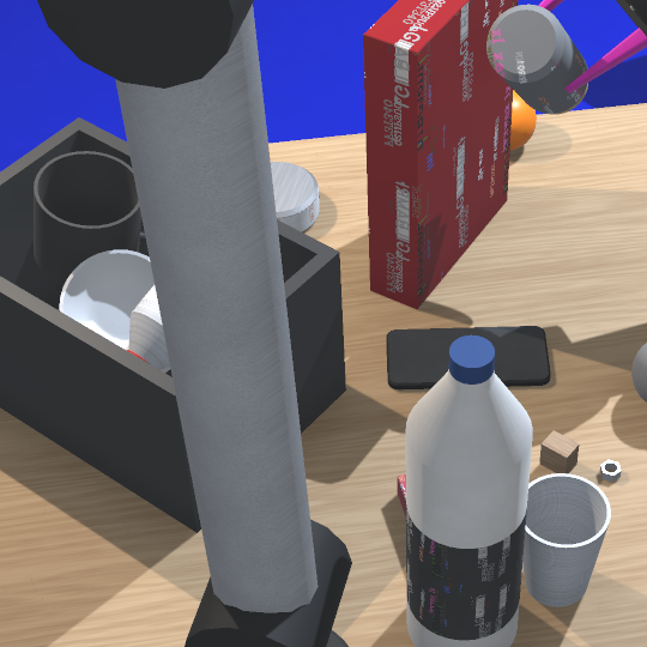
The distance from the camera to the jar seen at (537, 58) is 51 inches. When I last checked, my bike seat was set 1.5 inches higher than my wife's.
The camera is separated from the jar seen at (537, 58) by 51 inches.
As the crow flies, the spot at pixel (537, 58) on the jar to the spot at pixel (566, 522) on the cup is 14.8 inches.
